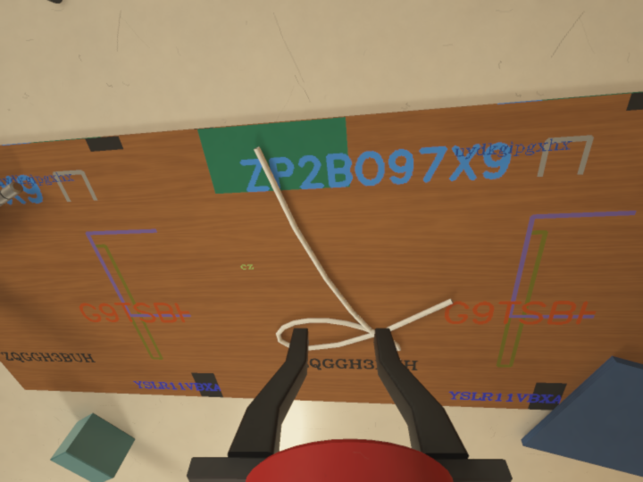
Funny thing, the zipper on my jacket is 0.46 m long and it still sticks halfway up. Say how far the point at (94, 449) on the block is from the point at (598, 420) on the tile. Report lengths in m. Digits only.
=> 0.398
